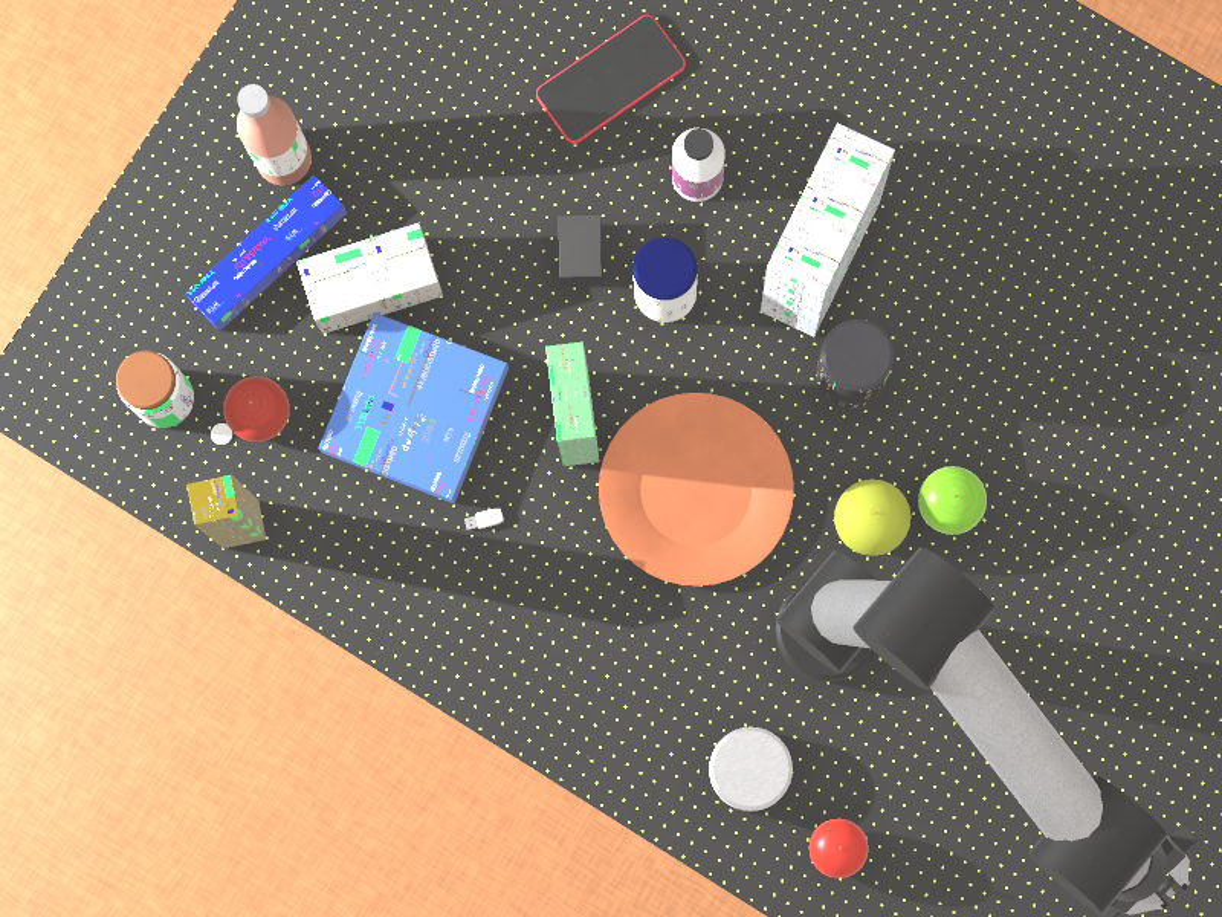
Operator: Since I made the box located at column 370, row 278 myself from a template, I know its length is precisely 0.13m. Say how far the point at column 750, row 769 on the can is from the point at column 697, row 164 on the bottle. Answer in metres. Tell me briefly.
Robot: Straight line: 0.61m.
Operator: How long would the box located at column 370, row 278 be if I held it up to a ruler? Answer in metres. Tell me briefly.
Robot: 0.13m end to end.
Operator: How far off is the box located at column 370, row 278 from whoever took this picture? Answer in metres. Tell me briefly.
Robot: Depth: 2.93m.
